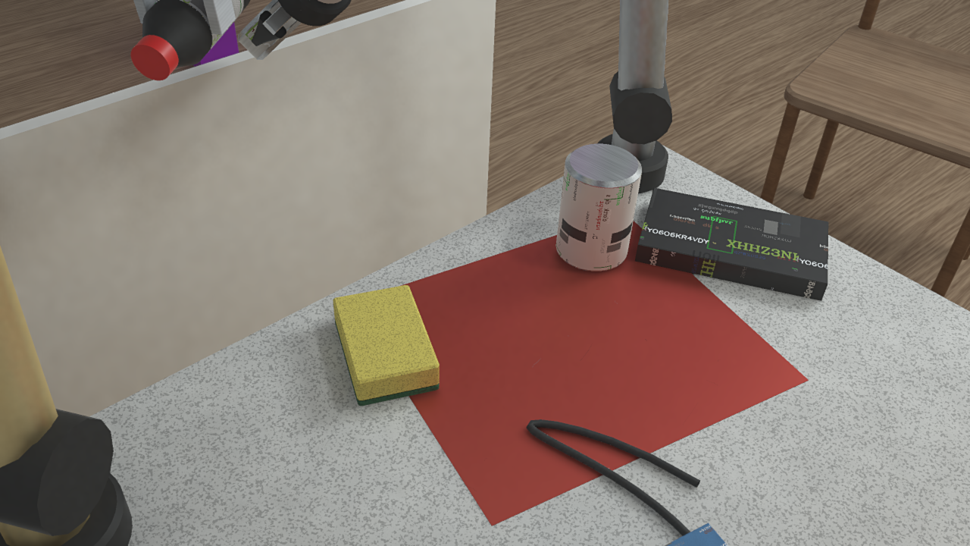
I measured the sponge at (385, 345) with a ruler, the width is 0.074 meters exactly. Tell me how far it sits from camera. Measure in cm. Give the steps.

Actual span ≈ 7.4 cm (your figure)
Edge pixels: (344, 355), (425, 332)
Span in the image = √((425 - 344)² + (355 - 332)²) = 84 px
Focal length ≈ 890 px
Depth = focal length × actual span / span in the image = 890 × 7.4 / 84 = 78.4 cm
